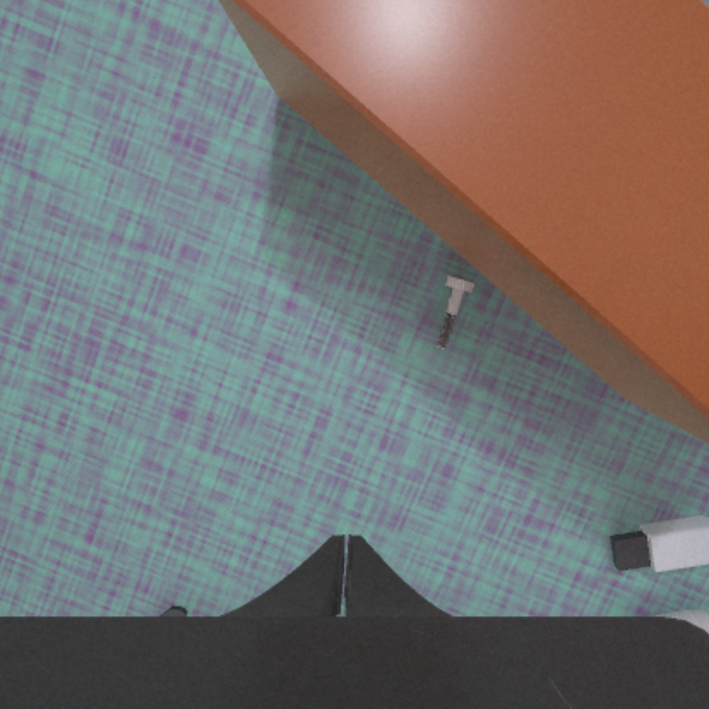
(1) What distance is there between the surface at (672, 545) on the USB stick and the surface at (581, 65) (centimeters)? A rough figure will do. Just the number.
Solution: 17
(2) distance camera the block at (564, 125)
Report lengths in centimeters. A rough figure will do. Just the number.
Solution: 11
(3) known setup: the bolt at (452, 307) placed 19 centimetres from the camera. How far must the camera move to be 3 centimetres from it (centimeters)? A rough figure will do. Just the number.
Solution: 16
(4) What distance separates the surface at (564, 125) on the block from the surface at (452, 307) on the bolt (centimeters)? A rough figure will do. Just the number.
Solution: 9
